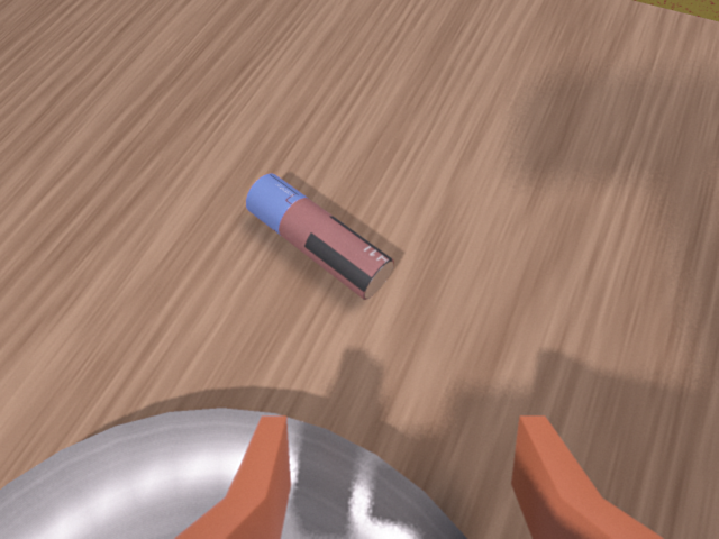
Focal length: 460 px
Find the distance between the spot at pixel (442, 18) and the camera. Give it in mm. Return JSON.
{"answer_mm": 273}
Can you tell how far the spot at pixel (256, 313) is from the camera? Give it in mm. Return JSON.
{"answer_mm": 199}
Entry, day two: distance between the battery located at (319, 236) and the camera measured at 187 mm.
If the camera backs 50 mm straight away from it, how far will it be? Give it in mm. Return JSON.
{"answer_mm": 237}
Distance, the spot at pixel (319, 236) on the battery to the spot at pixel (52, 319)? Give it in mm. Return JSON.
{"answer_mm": 122}
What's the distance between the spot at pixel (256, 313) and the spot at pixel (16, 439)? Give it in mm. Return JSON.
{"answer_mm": 103}
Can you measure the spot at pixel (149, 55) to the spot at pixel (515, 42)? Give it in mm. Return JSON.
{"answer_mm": 209}
